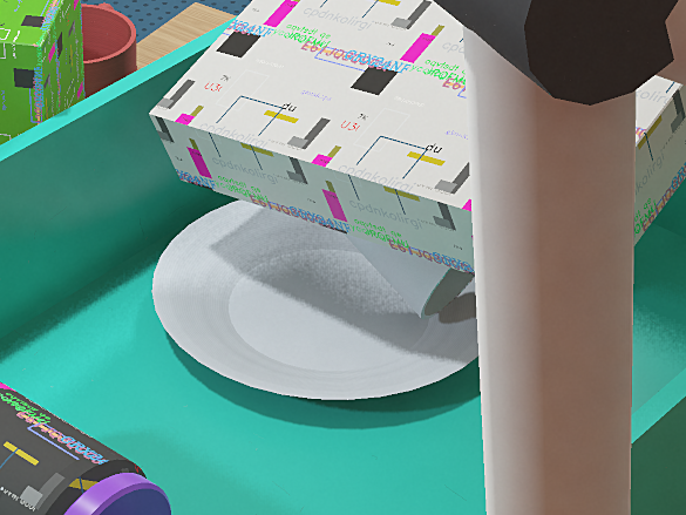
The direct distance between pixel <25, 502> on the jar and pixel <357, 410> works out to 0.247 meters.
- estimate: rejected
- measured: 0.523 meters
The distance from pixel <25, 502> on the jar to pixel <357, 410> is 0.523 meters.
